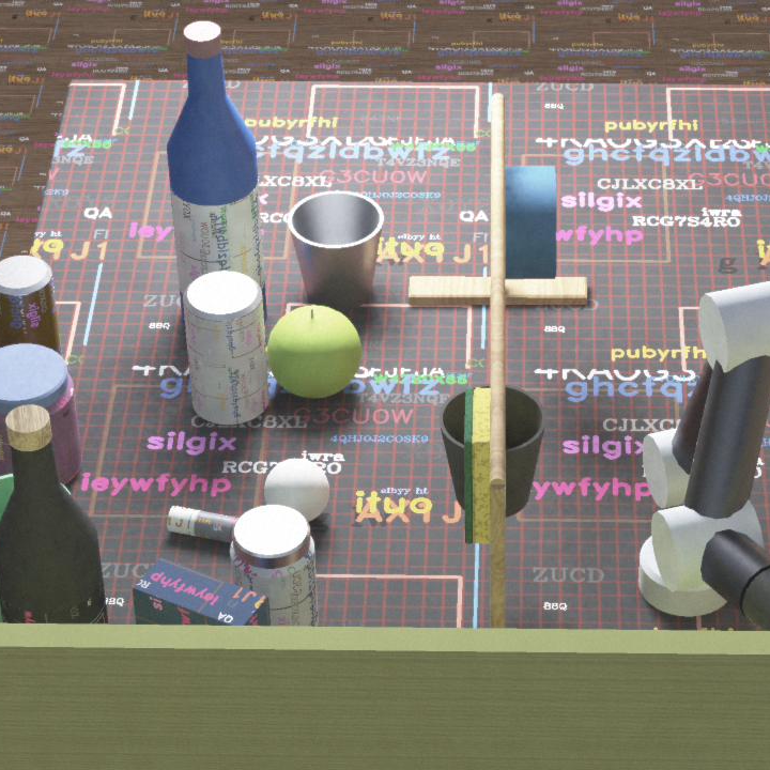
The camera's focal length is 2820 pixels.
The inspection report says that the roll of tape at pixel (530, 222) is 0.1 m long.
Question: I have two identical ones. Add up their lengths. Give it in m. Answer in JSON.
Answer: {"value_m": 0.2}

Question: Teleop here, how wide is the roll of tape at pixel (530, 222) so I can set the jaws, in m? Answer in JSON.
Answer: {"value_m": 0.05}

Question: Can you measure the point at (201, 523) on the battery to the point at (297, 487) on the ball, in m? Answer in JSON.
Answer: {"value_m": 0.09}

